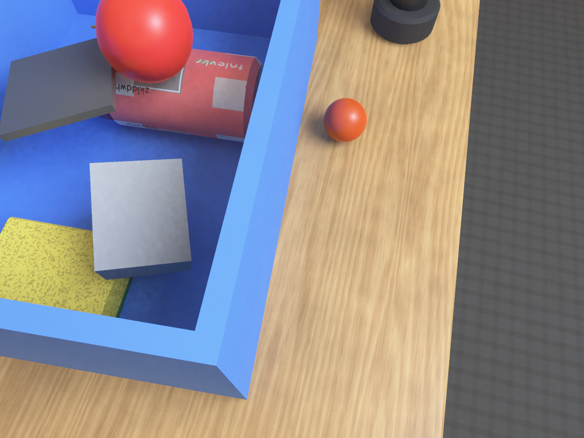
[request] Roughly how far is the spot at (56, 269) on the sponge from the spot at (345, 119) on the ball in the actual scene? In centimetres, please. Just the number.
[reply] 27.9
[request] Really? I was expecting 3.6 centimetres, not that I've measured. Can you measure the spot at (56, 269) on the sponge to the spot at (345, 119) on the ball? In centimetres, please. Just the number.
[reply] 27.9
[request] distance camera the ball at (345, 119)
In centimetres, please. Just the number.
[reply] 42.1
